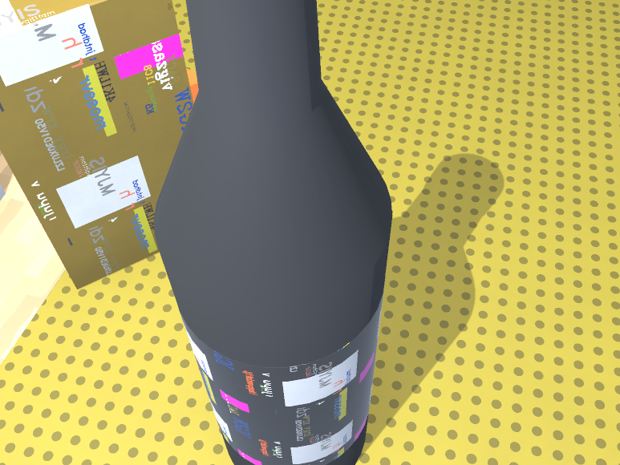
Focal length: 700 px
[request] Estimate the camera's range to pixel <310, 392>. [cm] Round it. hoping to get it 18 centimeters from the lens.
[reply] approximately 25 centimeters
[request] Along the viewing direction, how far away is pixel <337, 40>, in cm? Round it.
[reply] approximately 56 centimeters
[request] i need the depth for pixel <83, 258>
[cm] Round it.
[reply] approximately 41 centimeters
